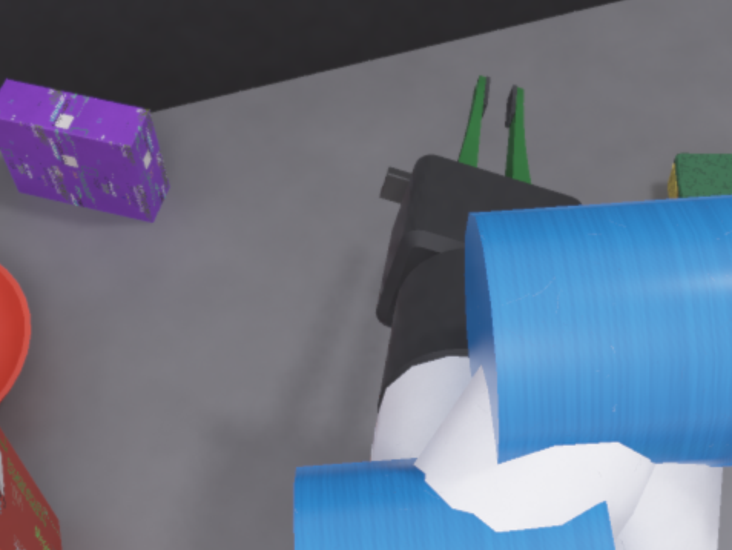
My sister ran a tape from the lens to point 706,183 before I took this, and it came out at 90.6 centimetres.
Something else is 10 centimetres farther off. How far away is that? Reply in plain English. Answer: Going by the figure you gave, it's 100.6 centimetres.
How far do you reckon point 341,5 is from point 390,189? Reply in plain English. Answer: It comes to 62.6 centimetres.
